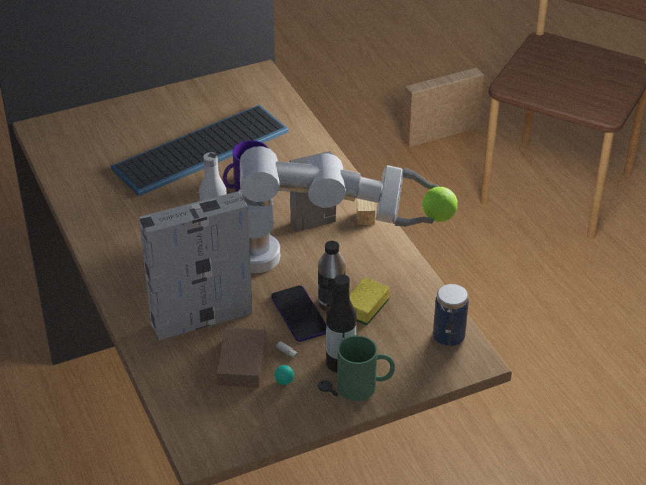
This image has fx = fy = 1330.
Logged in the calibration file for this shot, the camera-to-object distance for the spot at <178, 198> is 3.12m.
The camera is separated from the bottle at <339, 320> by 2.6m.
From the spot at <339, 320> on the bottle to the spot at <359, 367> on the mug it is 0.1m.
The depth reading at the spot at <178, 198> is 3.12m.
